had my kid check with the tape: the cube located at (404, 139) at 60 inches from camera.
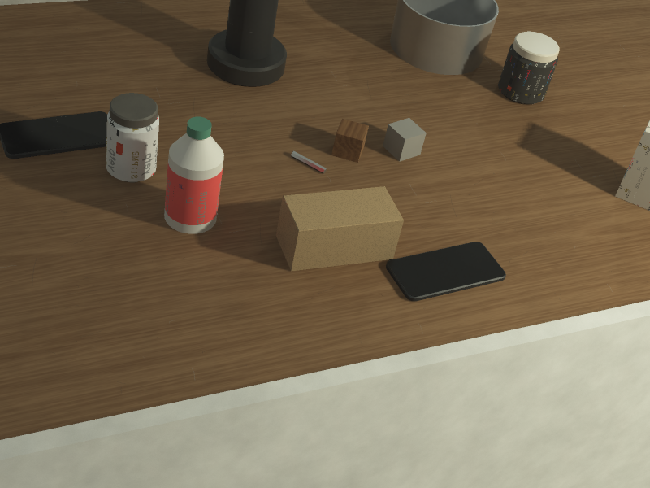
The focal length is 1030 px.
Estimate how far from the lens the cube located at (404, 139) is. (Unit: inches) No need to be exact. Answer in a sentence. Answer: Seen from the camera, the cube located at (404, 139) lies at a depth of 60 inches.
